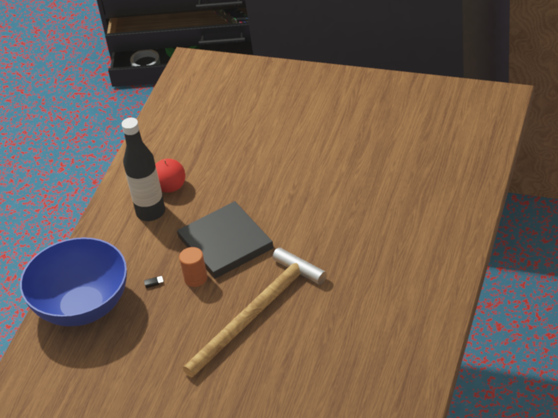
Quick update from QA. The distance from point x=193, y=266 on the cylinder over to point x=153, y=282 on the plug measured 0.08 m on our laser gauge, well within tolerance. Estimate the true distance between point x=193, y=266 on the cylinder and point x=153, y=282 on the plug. 0.08 m, going by the figure you gave.
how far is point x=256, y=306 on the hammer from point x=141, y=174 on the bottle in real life I get 0.3 m.
